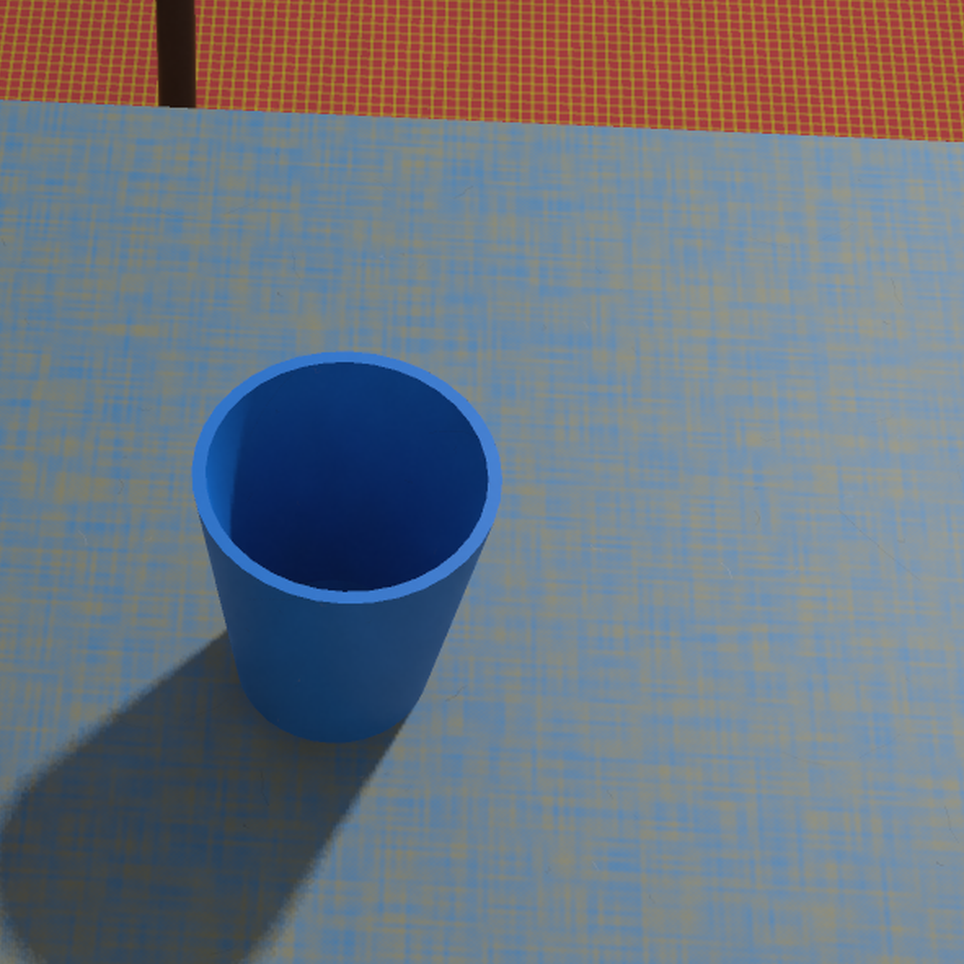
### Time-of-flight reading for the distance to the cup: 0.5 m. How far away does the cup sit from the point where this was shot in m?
0.5

